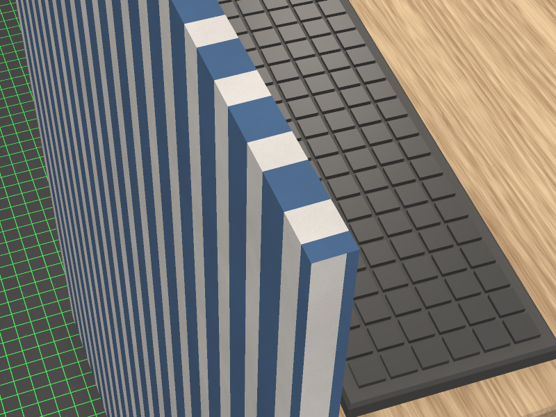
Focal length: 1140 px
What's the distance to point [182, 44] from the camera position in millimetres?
535 mm.
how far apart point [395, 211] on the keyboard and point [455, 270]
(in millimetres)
I get 58 mm.
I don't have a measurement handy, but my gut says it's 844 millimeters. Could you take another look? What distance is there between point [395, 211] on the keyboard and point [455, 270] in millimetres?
Close to 58 mm.
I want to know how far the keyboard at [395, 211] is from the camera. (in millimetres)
The keyboard at [395, 211] sits about 709 mm away.
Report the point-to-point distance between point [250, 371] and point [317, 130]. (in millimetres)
219 mm
